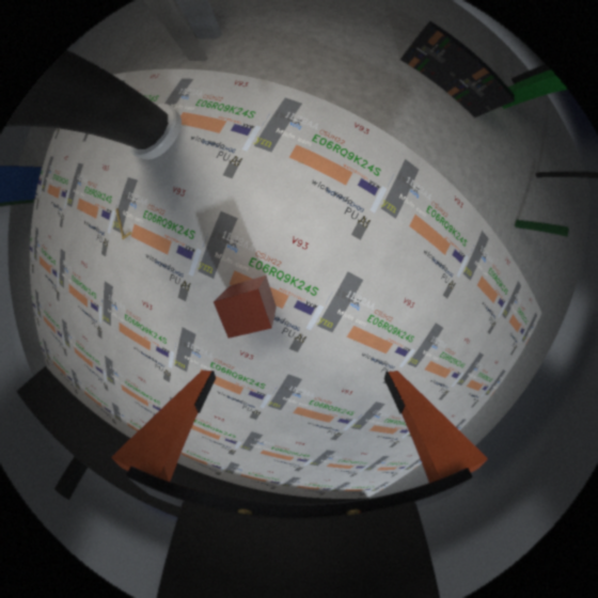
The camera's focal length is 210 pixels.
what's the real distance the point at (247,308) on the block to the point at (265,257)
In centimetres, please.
8
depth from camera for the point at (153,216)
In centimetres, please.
24
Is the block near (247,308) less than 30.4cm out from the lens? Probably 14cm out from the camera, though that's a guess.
yep
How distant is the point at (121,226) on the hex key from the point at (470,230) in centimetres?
56.1
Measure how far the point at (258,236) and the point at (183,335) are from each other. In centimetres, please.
19.8
